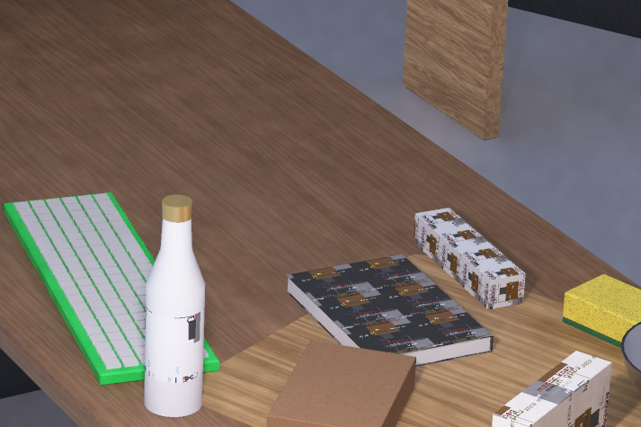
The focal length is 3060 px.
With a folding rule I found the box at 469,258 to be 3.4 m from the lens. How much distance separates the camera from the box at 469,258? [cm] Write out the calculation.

Depth = 340.0 cm (your figure)
Answer: 340.0 cm
